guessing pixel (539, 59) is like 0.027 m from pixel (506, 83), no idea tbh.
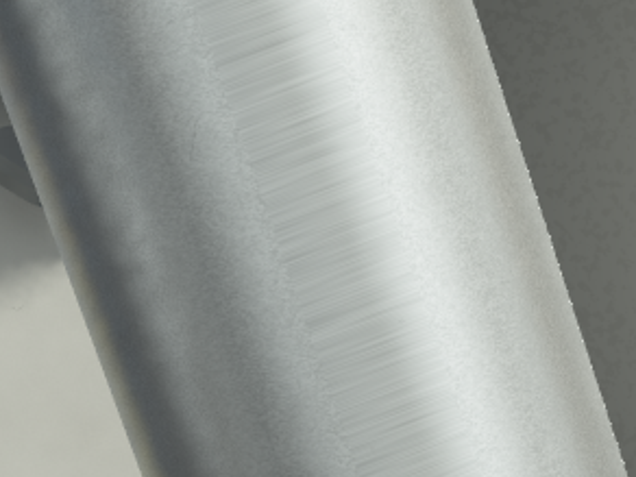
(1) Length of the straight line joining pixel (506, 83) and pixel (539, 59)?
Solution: ~0.024 m
